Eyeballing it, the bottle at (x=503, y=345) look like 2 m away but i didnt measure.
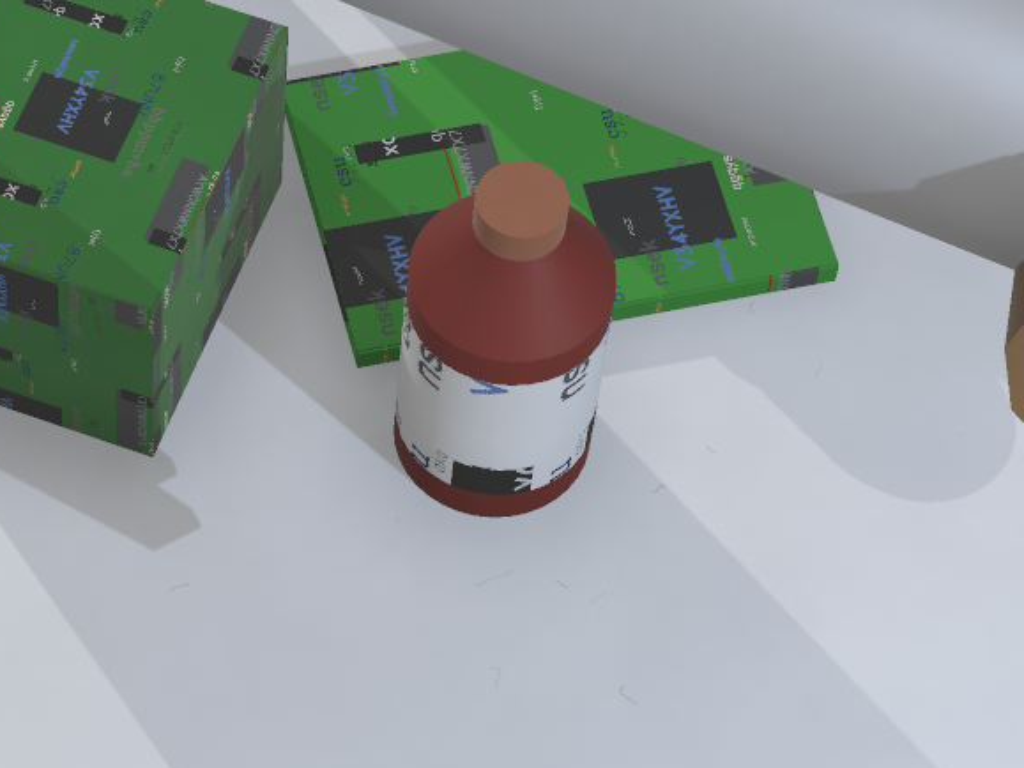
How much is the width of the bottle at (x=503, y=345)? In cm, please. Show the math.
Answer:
Depth ≈ 143.0 cm
Edge pixels: (403, 327), (605, 350)
Apparent size = √((605 − 403)² + (350 − 327)²) = 203 px
Focal length ≈ 4360 px
Actual size = depth × apparent size / focal length = 143.0 × 203 / 4360 = 6.7 cm
